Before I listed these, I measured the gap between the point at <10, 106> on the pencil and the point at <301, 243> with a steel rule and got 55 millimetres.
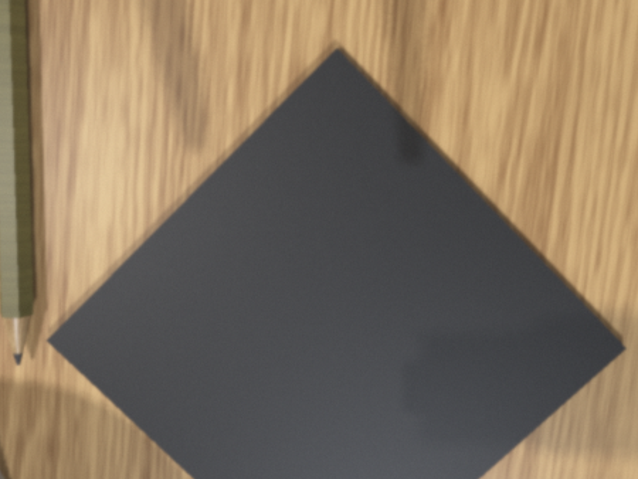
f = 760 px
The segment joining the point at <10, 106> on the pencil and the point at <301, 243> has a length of 55 millimetres.
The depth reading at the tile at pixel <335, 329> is 139 millimetres.
